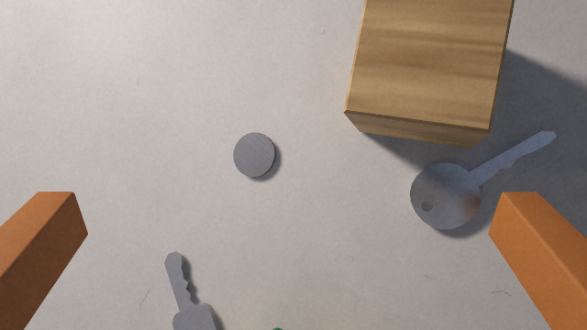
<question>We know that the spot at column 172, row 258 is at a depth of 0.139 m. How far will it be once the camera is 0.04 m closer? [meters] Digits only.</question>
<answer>0.099</answer>
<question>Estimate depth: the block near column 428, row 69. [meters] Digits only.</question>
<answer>0.089</answer>
